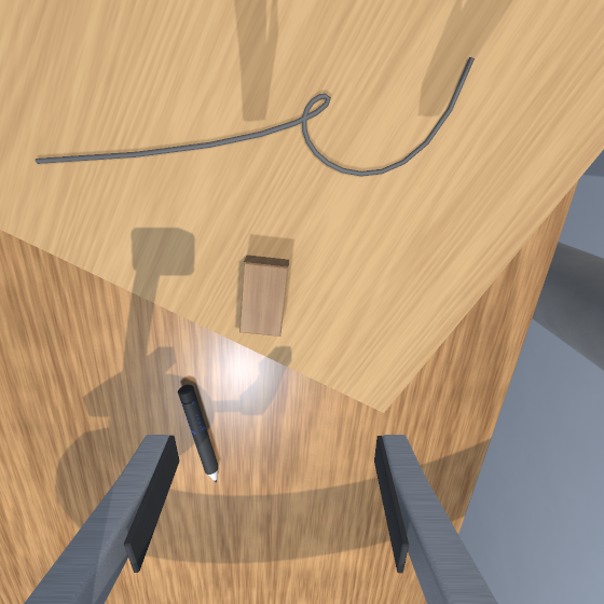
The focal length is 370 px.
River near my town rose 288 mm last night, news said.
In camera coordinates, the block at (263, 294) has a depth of 242 mm.
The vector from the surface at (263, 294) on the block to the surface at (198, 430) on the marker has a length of 135 mm.
